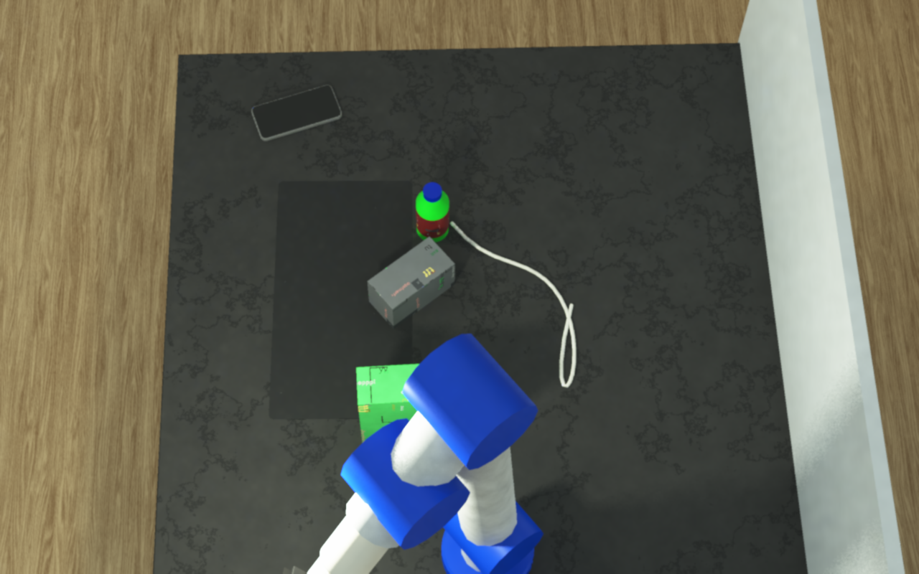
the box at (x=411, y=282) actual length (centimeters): 14
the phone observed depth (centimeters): 286
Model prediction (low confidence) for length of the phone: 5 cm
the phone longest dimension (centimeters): 15
